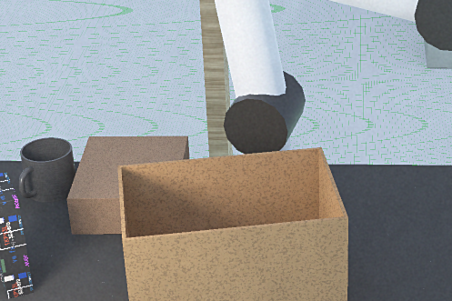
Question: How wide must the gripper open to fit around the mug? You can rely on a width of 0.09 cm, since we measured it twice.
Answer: Roughly 0.09 m. The 0.09 cm figure must have the wrong number or unit.

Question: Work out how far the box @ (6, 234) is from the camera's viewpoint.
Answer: Roughly 1.72 m

